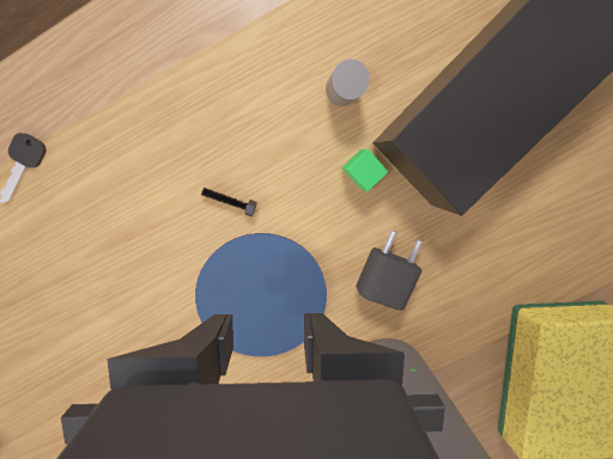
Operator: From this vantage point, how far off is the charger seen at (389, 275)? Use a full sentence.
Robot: Seen from the camera, the charger seen at (389, 275) lies at a depth of 22.2 cm.
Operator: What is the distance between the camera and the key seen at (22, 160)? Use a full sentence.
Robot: The depth at the key seen at (22, 160) is 21.3 cm.
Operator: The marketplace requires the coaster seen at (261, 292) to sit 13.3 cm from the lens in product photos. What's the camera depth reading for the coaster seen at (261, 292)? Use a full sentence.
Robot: The coaster seen at (261, 292) is at a depth of 24.1 cm.
